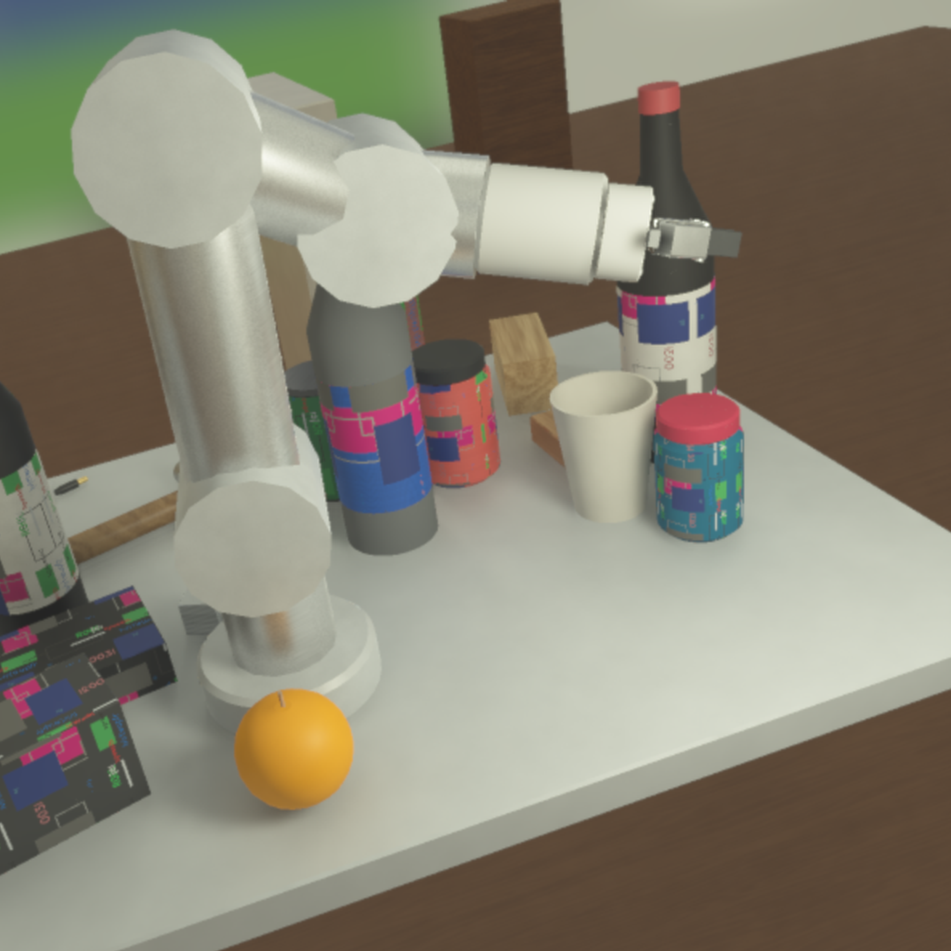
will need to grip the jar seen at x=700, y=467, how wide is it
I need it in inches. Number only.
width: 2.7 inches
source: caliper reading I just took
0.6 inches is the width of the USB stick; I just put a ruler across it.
2.7
